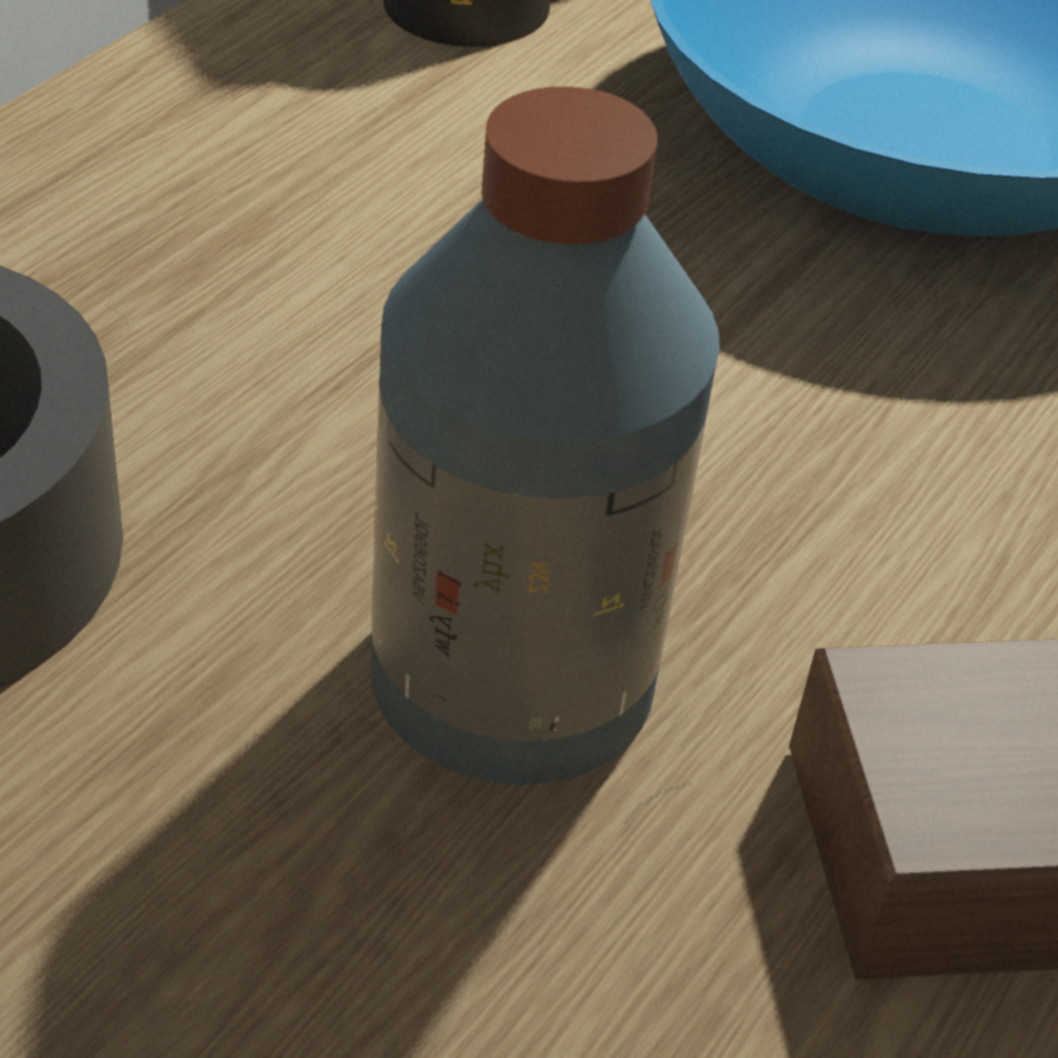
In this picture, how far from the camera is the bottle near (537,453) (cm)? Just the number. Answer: 34.6
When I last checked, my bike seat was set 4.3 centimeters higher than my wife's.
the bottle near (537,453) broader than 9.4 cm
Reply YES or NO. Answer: NO
